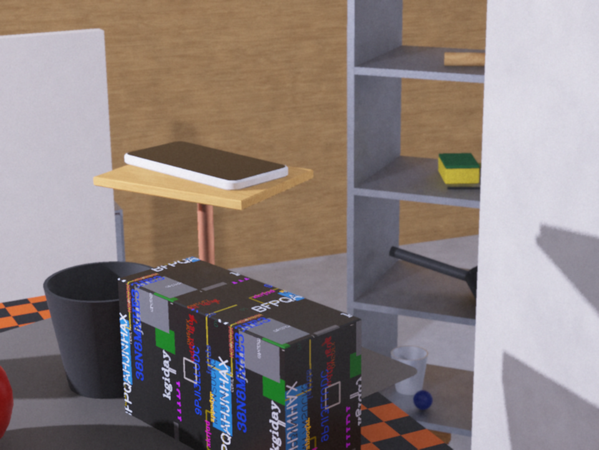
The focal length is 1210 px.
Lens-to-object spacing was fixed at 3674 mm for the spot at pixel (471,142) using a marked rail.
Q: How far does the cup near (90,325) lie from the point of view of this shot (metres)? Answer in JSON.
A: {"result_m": 0.758}
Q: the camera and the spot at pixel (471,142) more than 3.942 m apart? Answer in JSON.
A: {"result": false}
